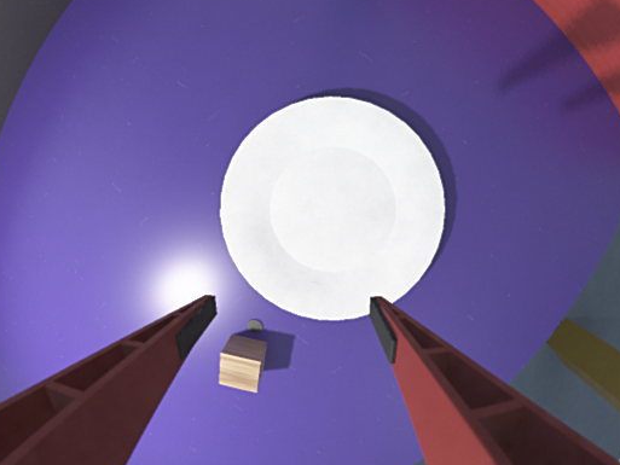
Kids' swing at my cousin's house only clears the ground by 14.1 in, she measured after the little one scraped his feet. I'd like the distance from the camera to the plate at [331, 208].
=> The depth is 13.9 in.
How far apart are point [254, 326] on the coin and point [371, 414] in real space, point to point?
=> Approximately 9.2 in.
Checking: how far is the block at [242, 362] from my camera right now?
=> The depth is 13.2 in.
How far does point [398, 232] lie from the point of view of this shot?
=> About 13.8 in from the camera.
